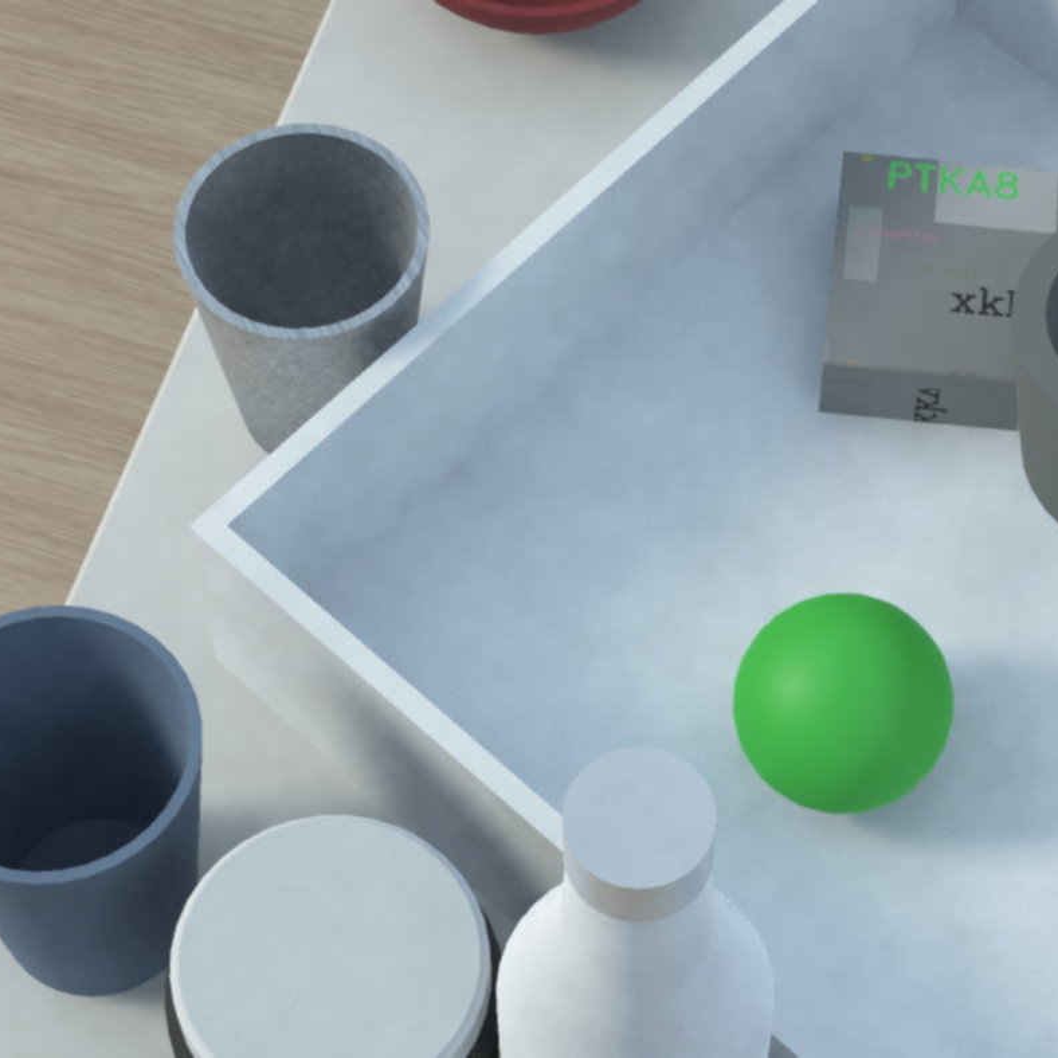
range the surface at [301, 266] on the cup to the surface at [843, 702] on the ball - 20.3 centimeters
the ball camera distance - 93.4 centimeters
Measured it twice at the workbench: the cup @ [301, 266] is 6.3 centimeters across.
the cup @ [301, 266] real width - 6.3 centimeters
